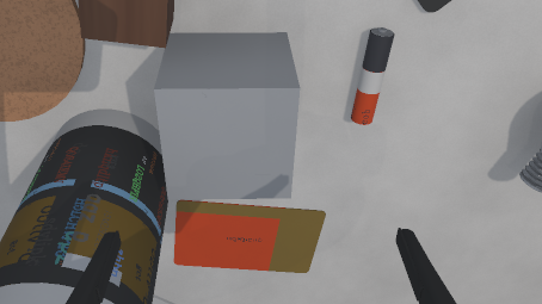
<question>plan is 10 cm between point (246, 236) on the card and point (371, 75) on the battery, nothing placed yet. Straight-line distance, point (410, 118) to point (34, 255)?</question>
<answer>18.1 cm.</answer>
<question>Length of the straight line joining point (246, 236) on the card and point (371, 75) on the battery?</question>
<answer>12.3 cm.</answer>
